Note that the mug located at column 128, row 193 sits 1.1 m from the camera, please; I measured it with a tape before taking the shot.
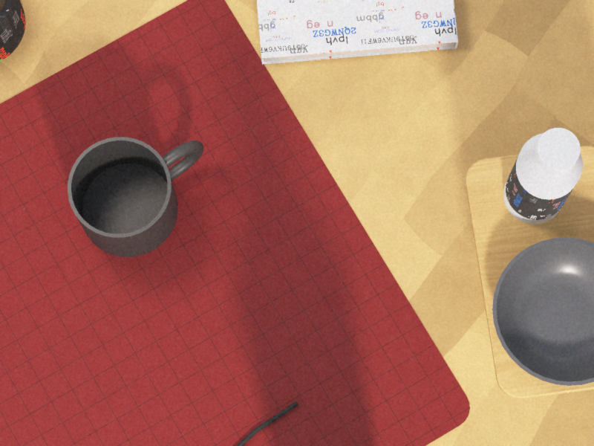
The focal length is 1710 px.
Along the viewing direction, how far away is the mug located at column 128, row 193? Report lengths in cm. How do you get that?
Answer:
Depth = 110.0 cm (from the question)
No estimate is needed, so the answer is 110.0 cm.
